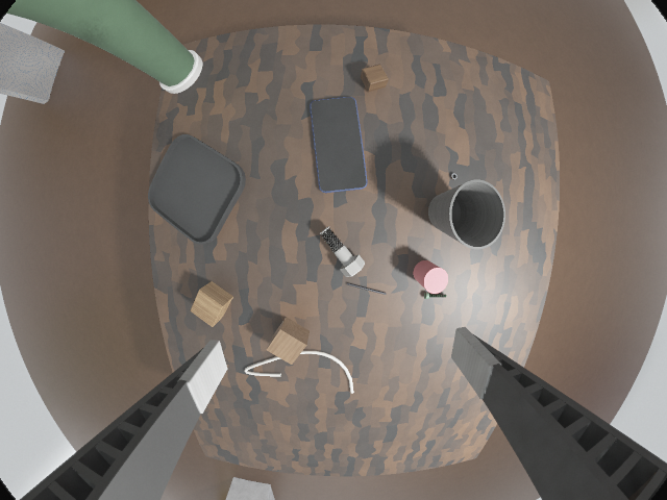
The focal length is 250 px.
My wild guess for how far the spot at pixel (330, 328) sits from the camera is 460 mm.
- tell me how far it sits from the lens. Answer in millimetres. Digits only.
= 407
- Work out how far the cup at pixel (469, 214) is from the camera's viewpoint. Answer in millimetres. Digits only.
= 346
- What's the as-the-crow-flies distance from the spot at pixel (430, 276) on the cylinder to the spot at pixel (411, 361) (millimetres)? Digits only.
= 188
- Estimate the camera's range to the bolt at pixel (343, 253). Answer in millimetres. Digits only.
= 360
